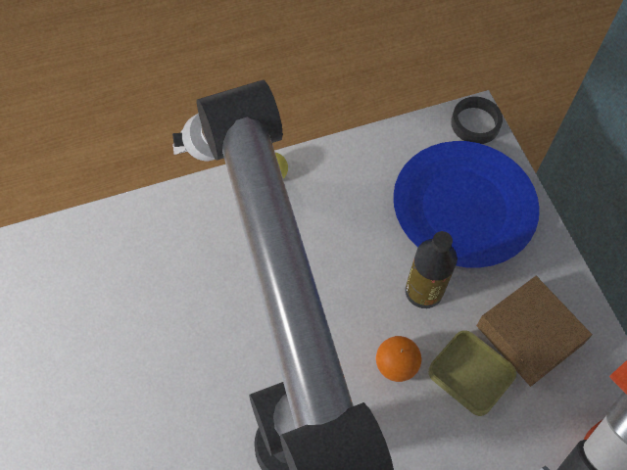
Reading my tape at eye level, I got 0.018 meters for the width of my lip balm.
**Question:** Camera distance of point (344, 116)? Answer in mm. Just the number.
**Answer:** 2469

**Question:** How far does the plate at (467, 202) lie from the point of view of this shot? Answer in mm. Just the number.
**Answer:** 1527

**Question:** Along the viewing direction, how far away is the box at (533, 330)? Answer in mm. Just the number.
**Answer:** 1367

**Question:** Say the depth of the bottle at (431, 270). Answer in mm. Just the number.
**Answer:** 1309

